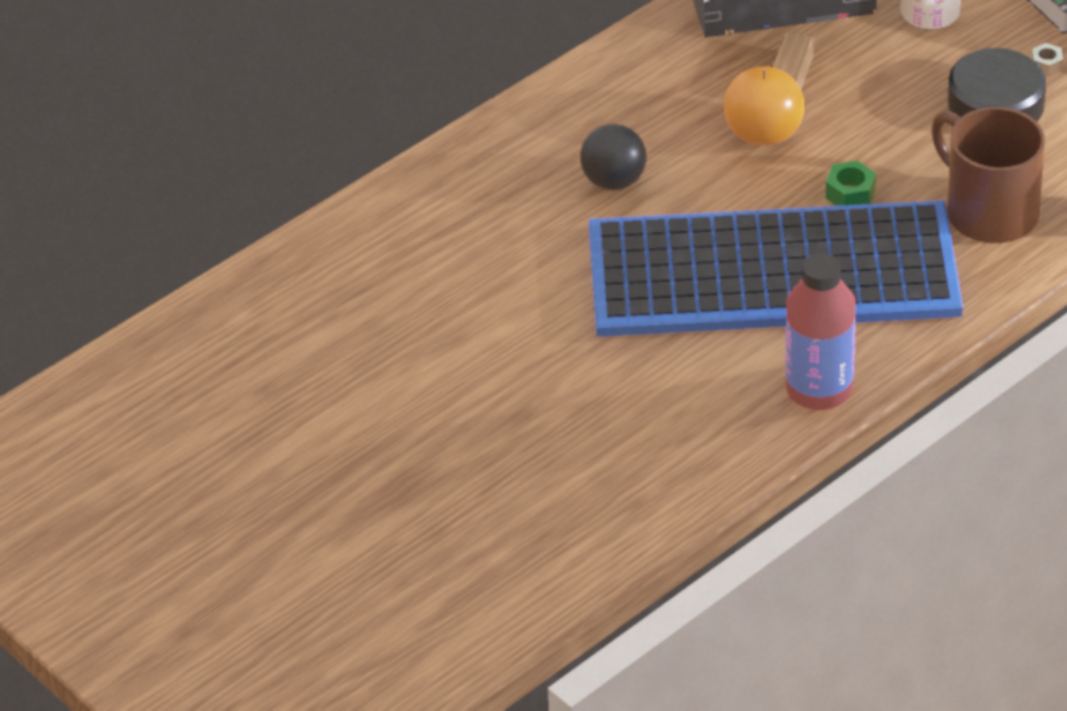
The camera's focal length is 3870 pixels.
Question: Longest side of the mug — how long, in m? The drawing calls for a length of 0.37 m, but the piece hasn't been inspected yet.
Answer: 0.11 m

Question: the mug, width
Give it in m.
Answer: 0.08 m

